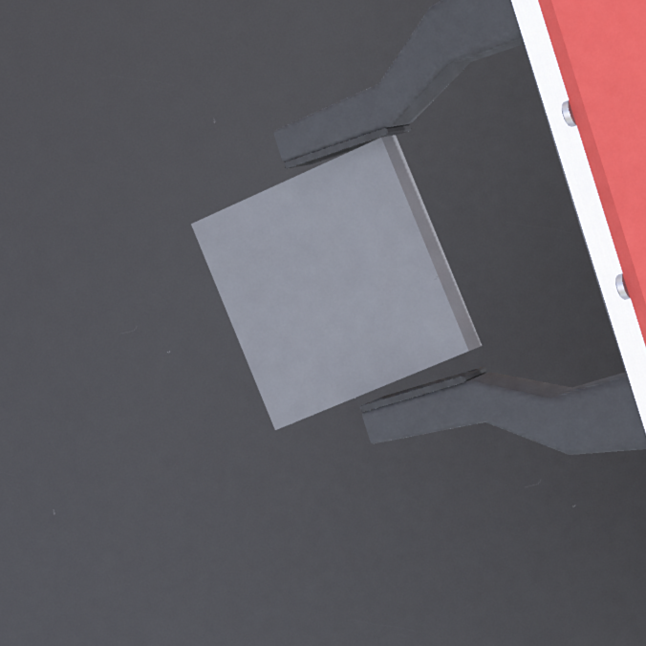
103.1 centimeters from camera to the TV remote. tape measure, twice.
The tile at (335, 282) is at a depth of 52.7 centimeters.
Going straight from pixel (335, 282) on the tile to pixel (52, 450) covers 98.6 centimeters.
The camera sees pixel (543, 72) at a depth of 49.8 centimeters.
